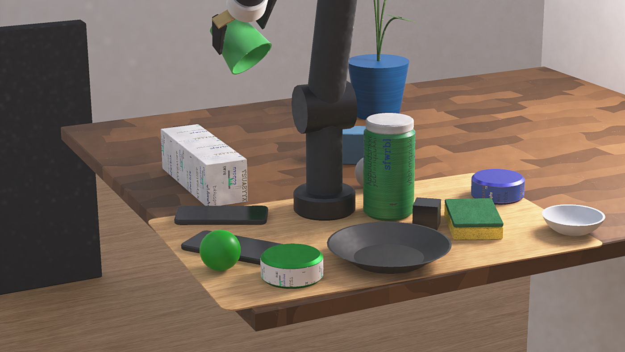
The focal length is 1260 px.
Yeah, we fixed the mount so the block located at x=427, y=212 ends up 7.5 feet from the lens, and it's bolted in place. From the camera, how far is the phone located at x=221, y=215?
7.7 feet
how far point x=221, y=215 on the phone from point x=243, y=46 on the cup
1.8 feet
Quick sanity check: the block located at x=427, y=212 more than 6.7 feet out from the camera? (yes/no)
yes
